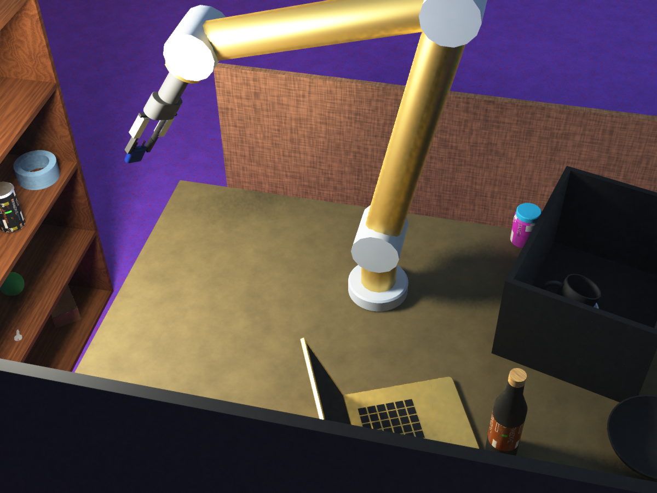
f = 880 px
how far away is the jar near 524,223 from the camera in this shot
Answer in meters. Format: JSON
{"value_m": 2.03}
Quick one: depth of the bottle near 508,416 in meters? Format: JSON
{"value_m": 1.57}
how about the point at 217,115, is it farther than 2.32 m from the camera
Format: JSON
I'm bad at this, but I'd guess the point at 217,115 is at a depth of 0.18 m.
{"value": true}
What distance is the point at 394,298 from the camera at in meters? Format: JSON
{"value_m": 1.92}
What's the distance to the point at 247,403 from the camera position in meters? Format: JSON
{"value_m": 1.77}
